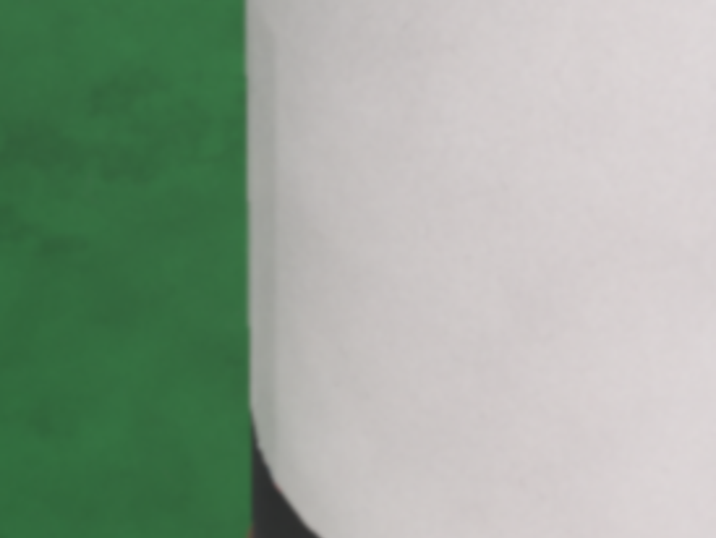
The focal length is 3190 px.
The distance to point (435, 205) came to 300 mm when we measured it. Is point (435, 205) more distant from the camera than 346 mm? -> No.
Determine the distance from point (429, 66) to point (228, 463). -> 1226 mm
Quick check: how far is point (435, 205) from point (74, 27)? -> It comes to 1456 mm.
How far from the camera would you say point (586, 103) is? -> The camera is 290 mm from point (586, 103).
